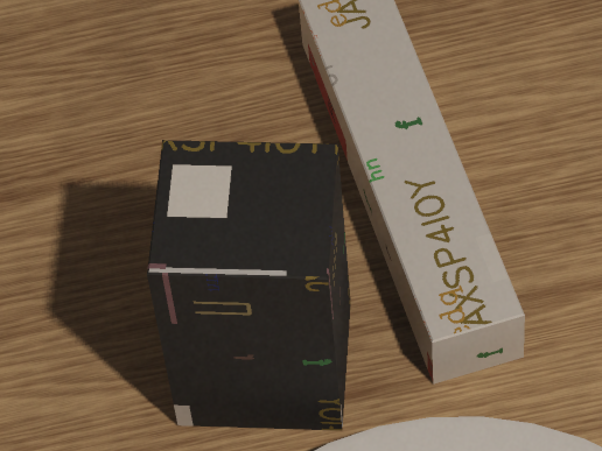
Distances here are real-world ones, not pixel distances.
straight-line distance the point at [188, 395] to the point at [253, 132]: 0.161 metres
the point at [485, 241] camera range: 1.149 metres
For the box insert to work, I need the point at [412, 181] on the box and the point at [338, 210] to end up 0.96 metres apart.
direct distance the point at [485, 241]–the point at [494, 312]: 0.036 metres
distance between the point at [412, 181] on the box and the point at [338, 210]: 0.088 metres
